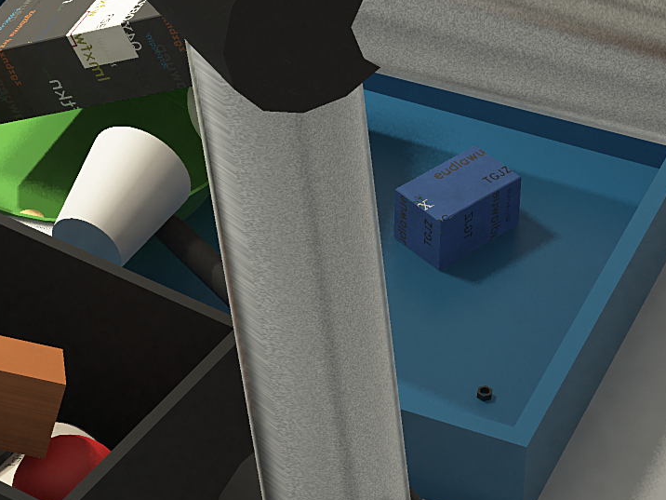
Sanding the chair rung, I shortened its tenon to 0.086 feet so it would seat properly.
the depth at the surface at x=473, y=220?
~6.9 feet
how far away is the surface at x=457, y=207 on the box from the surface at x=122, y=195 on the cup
~0.8 feet
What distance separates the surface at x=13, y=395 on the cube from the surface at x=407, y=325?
~1.3 feet
